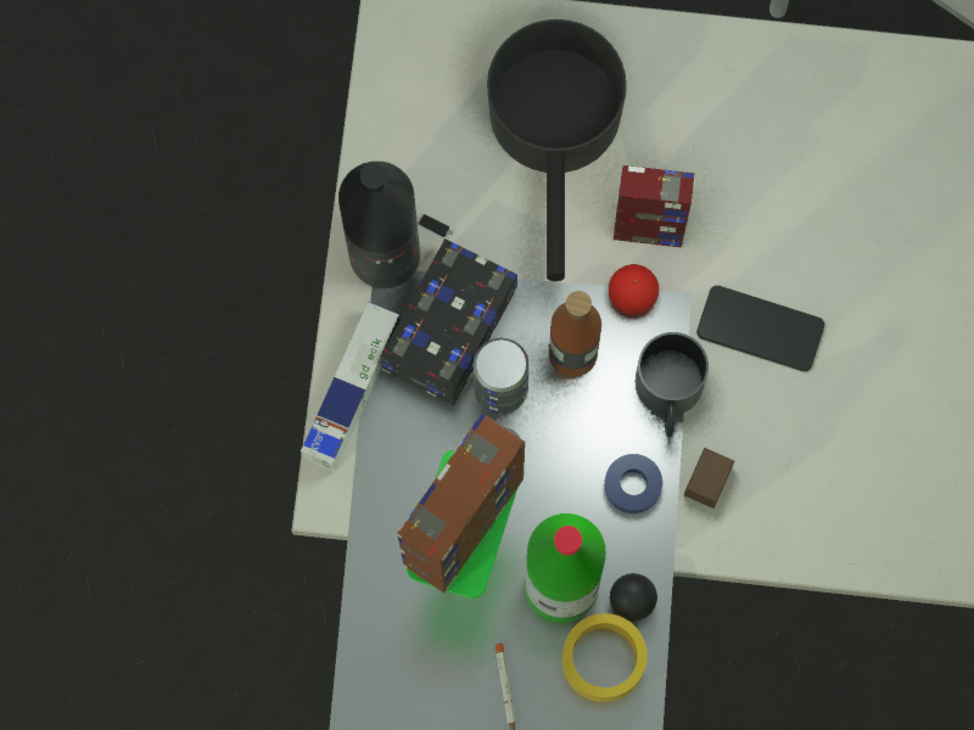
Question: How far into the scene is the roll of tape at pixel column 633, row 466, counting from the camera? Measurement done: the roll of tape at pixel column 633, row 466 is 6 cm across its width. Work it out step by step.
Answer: Actual span = 6.0 cm (from the question)
Edge pixels: (604, 483), (661, 483)
Span in the image = 661 − 604 = 57 px
Focal length ≈ 2700 px
Distance from the camera = focal length × actual span ÷ span in the image = 2700 × 6.0 ÷ 57 = 284.2 cm
